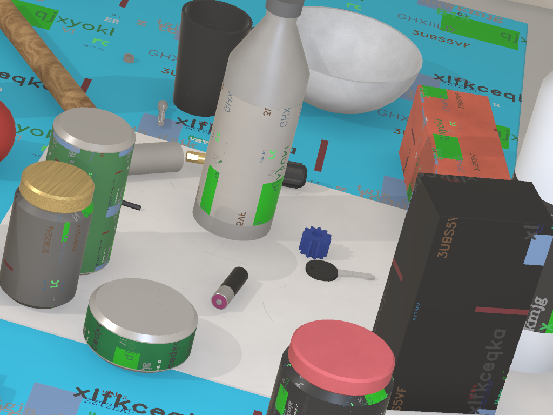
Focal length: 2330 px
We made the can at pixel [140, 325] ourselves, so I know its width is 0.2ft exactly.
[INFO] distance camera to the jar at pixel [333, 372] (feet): 3.9
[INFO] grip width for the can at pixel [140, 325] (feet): 0.2
